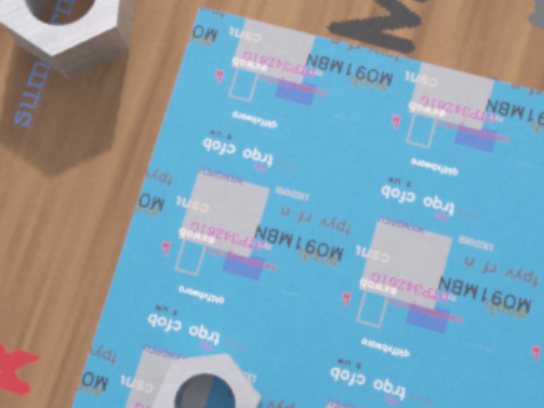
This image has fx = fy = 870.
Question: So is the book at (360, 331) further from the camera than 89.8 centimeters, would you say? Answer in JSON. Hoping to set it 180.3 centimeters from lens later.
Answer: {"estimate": false}

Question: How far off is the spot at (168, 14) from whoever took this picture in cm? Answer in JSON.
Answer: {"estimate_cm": 29.8}

